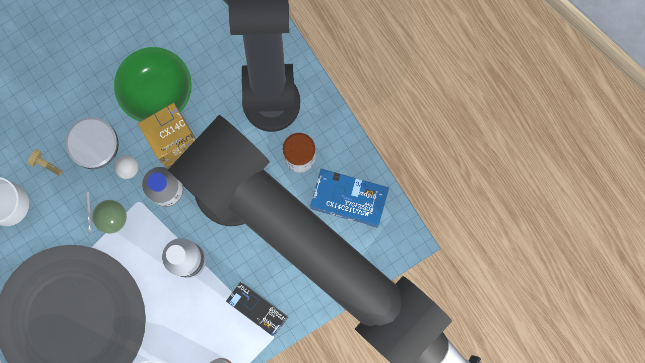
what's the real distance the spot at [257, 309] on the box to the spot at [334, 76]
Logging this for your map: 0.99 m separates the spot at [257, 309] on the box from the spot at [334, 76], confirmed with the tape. 0.99 m
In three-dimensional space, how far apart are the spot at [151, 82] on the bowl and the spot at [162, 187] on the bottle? 0.25 m
